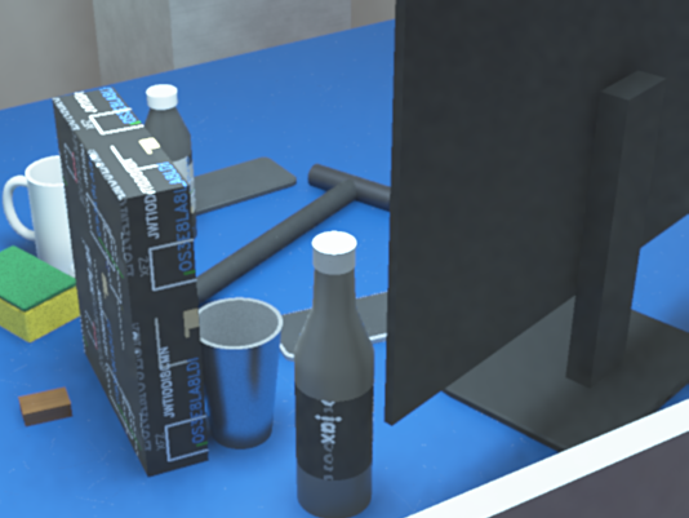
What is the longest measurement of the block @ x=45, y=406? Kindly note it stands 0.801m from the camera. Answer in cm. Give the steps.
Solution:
Depth = 80.1 cm (from the question)
Endpoints: (21, 412), (68, 401)
Apparent size = sqrt((68 - 21)^2 + (412 - 401)^2) = 48 px
Focal length: about 1280 px
Actual size = depth * apparent size / focal length = 80.1 * 48 / 1280 = 3.0 cm
